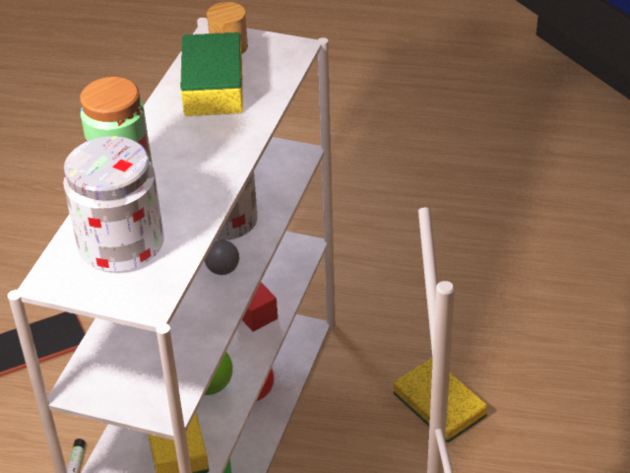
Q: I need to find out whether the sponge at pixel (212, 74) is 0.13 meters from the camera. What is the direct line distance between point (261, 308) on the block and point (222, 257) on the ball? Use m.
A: 0.18 m
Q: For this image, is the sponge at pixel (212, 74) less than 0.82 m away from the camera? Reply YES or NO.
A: NO
